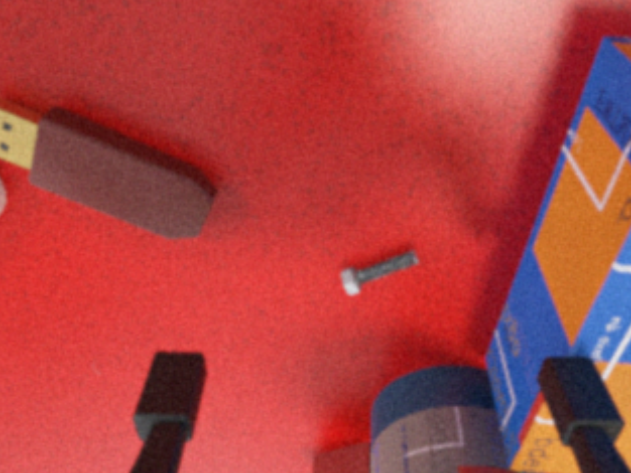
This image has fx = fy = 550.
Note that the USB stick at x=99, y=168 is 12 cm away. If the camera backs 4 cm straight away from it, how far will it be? That would be 16 cm.
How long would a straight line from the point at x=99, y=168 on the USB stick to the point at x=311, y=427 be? It comes to 11.1 cm.
